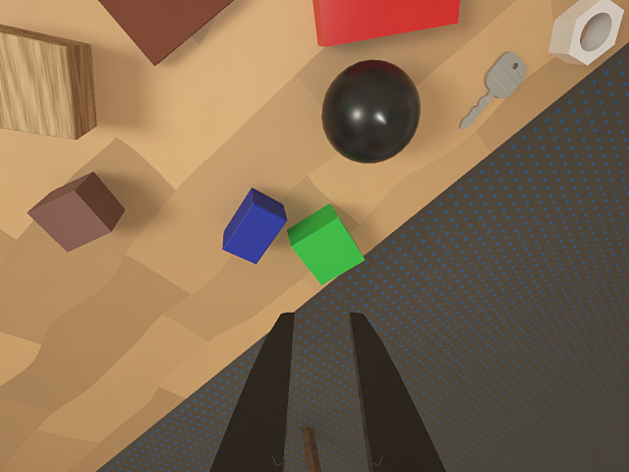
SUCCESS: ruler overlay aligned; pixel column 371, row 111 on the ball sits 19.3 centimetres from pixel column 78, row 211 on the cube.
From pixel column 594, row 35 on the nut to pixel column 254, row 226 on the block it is 28.5 centimetres.
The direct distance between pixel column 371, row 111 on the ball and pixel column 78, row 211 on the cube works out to 19.3 centimetres.
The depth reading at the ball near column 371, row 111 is 19.4 centimetres.
